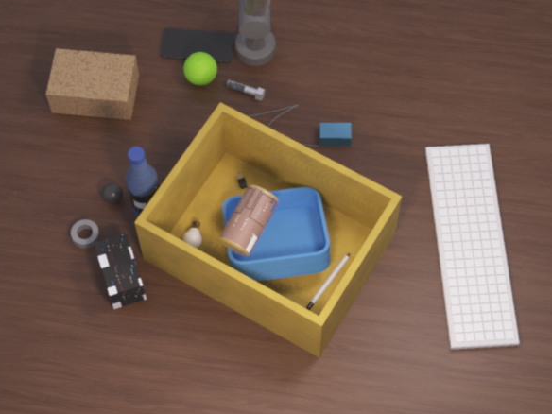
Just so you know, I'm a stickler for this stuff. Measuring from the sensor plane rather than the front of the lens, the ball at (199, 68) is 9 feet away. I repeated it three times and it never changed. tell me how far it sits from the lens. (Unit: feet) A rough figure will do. 9 feet
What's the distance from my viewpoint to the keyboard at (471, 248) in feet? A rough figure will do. 9 feet
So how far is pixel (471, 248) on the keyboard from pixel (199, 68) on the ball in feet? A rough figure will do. 2 feet
